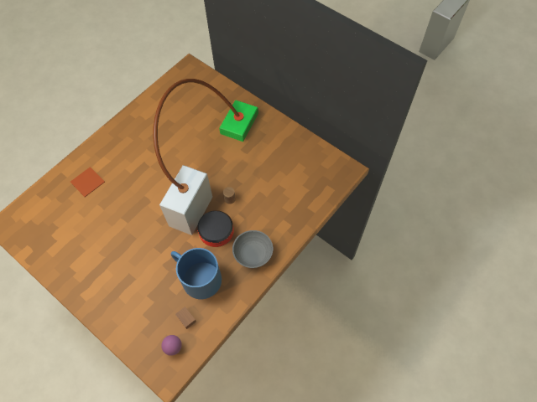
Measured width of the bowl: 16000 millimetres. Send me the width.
I think there's been a mix-up: it looks like 93 millimetres, not 16000 millimetres.
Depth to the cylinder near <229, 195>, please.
about 1225 millimetres
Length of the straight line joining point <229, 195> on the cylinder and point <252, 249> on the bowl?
about 145 millimetres
